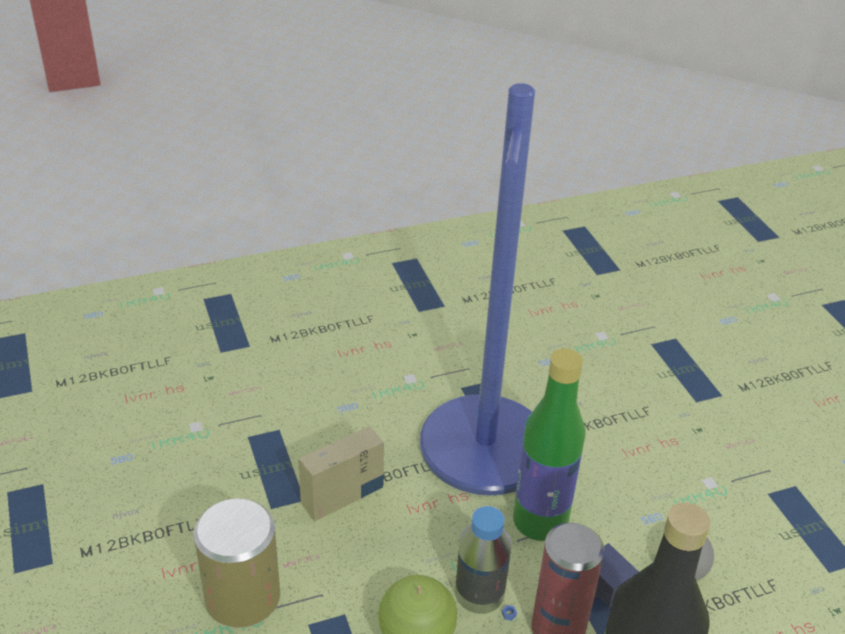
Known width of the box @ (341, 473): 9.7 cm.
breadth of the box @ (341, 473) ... 9.7 cm
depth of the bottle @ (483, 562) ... 101.1 cm
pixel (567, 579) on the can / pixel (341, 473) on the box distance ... 28.1 cm
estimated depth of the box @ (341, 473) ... 112.4 cm
